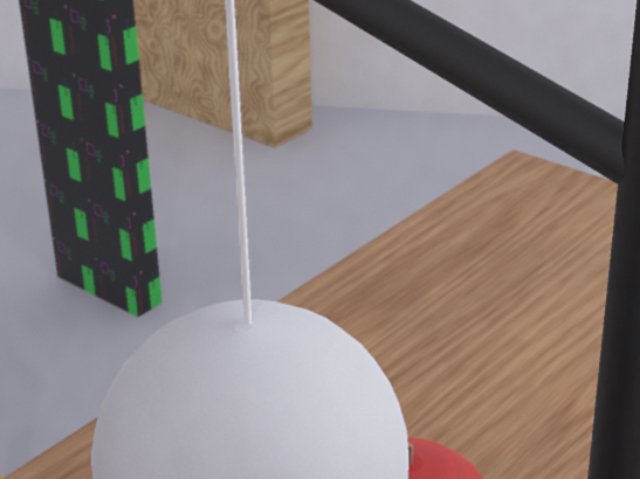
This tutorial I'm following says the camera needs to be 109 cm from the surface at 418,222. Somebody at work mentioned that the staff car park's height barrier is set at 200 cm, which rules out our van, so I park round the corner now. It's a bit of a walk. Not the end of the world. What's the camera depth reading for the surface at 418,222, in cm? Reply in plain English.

About 91 cm.

